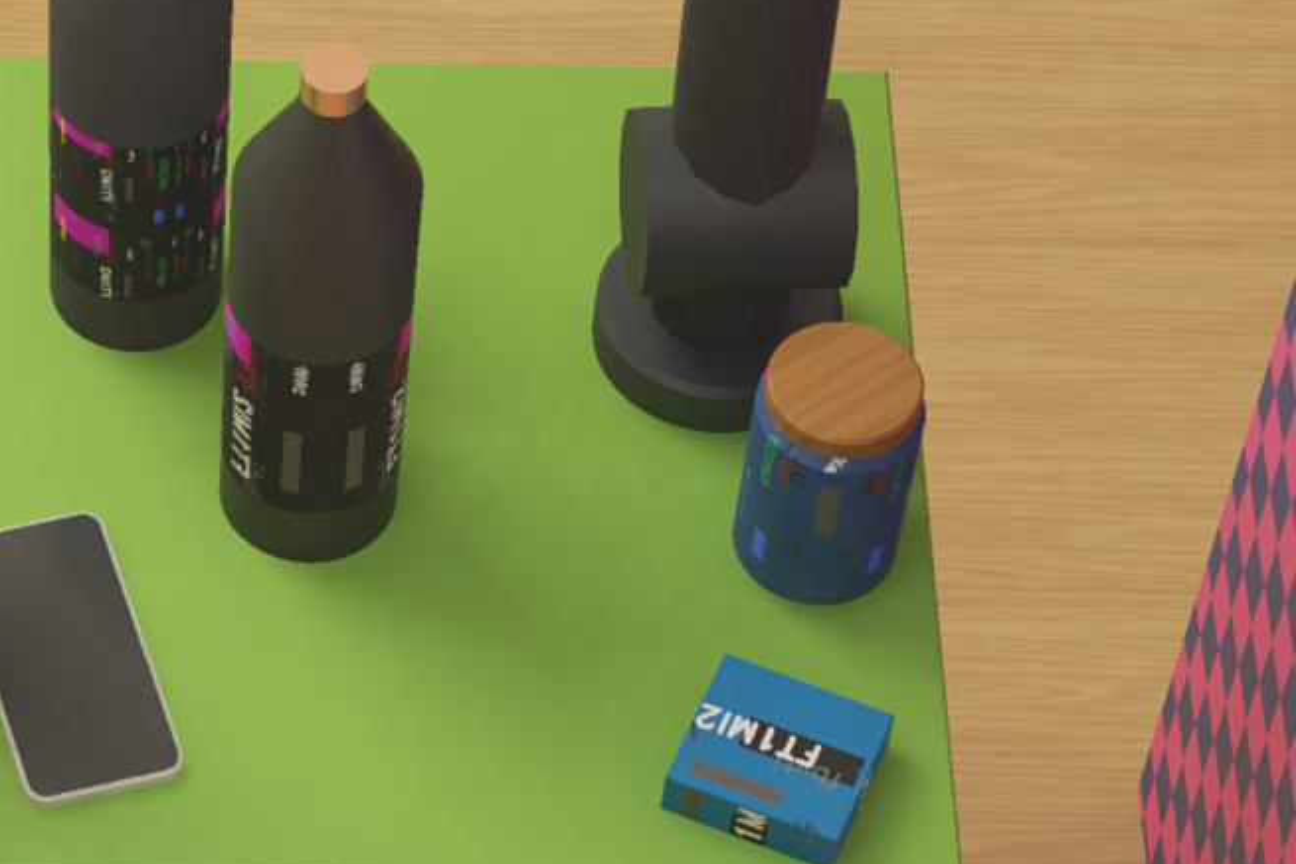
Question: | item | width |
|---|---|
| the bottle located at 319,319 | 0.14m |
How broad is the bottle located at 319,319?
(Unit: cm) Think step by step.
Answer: True span: about 14.0 cm (as stated)
There's nothing to calculate: the width is 14.0 cm.
